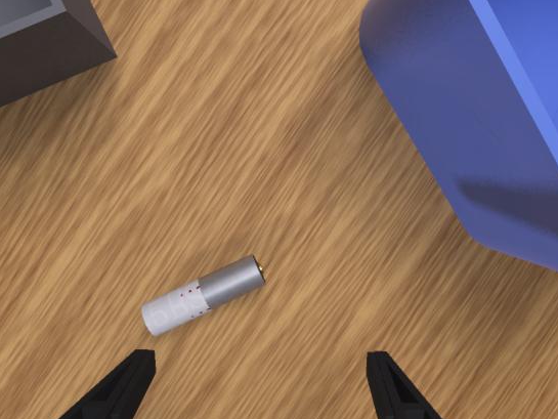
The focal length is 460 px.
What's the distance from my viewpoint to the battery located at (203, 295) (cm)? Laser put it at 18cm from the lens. 18 cm.
